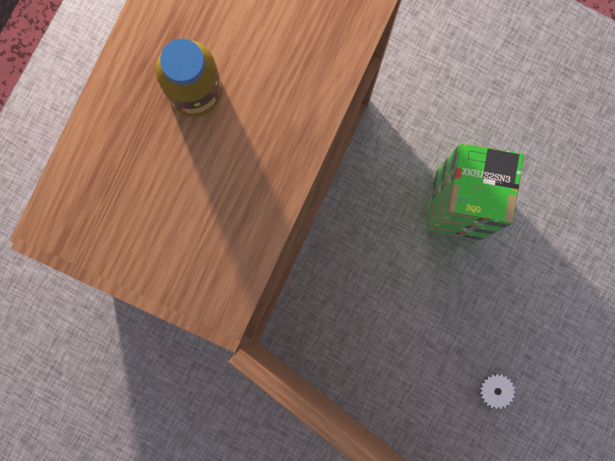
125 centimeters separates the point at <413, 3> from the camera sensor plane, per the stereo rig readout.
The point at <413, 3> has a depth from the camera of 125 centimeters.
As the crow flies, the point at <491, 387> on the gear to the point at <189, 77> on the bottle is 61 centimeters.
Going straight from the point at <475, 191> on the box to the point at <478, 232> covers 13 centimeters.
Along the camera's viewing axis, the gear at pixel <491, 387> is 120 centimeters out.
